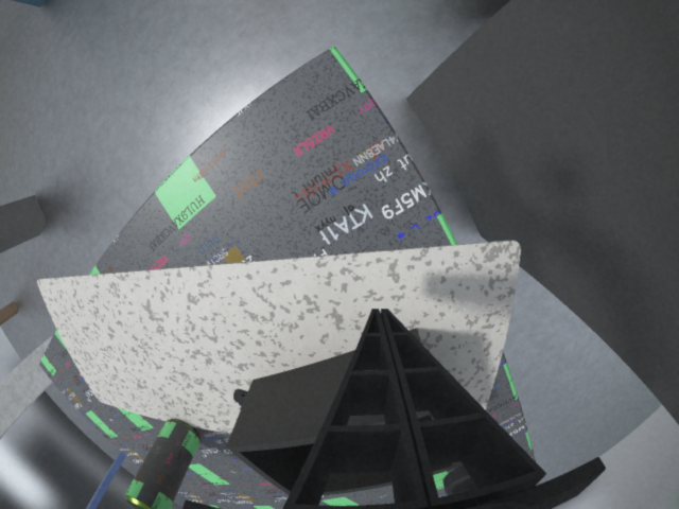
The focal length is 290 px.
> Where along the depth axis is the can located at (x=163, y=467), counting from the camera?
8.6 in
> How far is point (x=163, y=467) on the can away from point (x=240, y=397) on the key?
5.6 in
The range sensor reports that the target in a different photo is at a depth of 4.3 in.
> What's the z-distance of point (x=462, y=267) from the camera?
7.8 in
